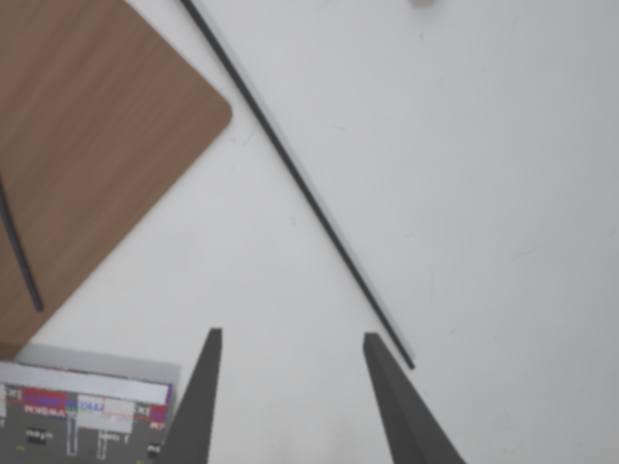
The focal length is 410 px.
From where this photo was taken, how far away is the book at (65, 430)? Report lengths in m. 0.256 m.
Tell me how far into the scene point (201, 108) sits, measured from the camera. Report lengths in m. 0.208 m.
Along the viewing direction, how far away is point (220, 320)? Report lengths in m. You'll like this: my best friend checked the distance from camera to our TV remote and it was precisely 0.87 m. 0.264 m.
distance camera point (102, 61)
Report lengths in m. 0.191 m.
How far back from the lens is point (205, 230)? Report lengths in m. 0.237 m.
